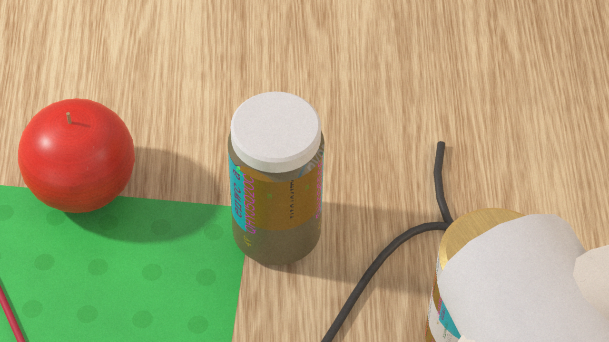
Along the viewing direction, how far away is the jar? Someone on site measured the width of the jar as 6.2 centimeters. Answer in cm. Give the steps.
Real size ≈ 6.2 cm (from the question)
Opposite edges: (229, 178), (322, 178)
Size in pixels = 322 - 229 = 93 px
Focal length ≈ 1330 px
Depth = focal length * real size / size in pixels = 1330 * 6.2 / 93 = 88.7 cm
